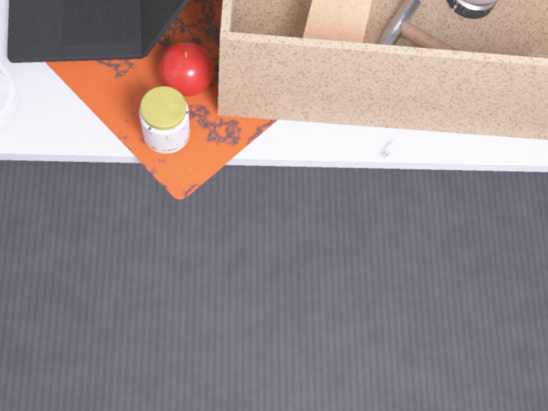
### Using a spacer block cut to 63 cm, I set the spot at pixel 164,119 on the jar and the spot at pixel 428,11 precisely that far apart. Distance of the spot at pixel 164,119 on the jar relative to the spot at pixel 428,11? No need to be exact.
63 cm

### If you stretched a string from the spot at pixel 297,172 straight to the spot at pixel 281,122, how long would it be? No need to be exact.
84 cm

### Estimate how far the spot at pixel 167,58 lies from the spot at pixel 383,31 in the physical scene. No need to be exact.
46 cm

